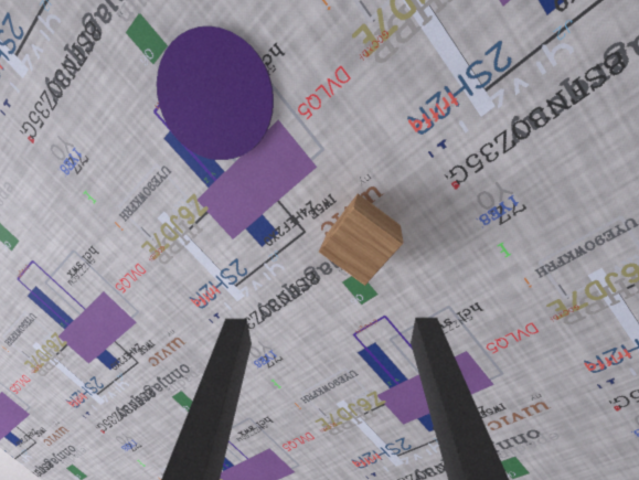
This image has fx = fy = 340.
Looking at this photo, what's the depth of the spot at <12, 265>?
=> Roughly 13.3 inches.
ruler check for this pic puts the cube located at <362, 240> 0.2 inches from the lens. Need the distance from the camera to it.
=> I think there's been a mix-up: it looks like 8.8 inches, not 0.2 inches.
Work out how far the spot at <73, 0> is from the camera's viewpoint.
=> About 9.5 inches from the camera.
